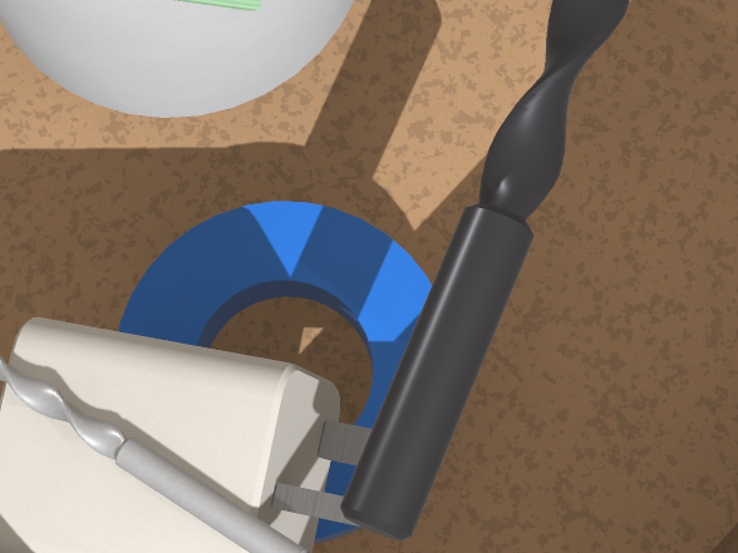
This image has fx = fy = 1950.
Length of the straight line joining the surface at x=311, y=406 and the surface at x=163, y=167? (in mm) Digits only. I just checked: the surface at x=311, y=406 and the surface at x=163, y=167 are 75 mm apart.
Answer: 75
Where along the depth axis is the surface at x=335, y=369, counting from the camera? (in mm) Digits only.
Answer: 365
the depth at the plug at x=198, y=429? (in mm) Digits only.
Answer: 303
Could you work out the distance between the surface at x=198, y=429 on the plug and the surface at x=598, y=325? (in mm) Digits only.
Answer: 95
